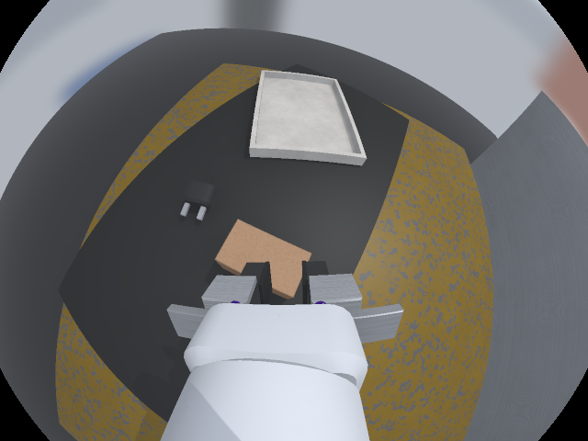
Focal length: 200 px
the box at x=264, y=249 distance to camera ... 0.18m
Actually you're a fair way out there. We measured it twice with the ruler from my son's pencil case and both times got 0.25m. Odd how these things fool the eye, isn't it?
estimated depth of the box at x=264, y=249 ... 0.25m
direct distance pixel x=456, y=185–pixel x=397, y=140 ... 0.227m
